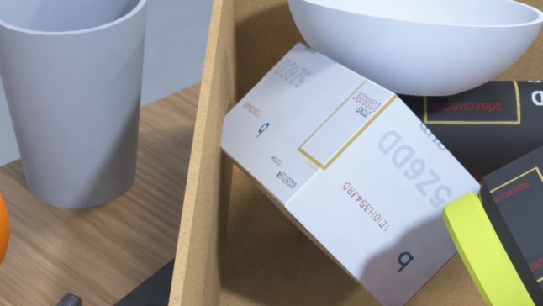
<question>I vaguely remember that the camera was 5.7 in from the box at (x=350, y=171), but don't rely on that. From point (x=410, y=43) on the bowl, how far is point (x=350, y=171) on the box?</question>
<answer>Around 3.5 in.</answer>
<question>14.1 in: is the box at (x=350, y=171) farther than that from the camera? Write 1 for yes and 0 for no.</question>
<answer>1</answer>
